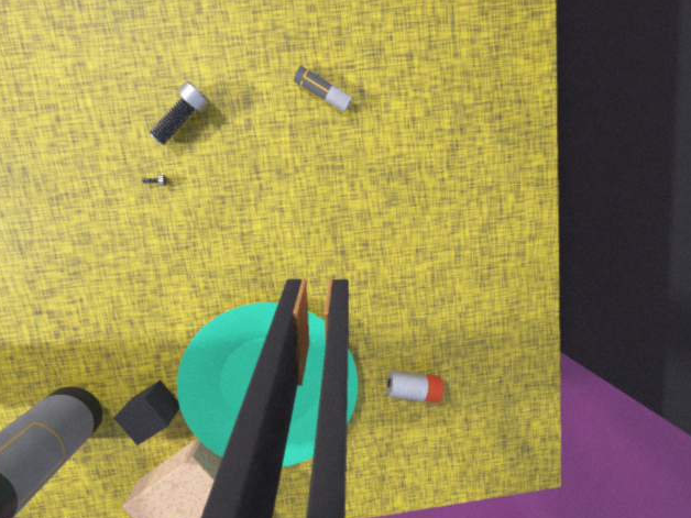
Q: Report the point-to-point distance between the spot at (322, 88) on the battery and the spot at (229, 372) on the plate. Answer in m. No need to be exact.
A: 0.27 meters.
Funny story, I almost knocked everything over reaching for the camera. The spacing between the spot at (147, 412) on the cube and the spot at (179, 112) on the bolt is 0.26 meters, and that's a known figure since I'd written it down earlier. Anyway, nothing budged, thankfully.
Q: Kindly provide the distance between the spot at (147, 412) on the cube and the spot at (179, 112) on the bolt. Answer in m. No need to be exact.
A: 0.26 meters.
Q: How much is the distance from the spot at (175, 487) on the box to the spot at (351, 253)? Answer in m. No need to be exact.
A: 0.27 meters.
